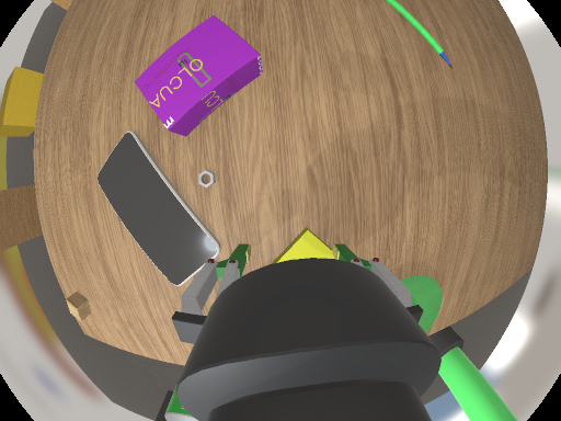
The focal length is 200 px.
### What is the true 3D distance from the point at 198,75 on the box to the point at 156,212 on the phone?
Straight line: 122 mm.

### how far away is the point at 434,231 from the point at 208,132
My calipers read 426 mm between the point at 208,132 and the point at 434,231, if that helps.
No need to estimate: it's 426 mm.

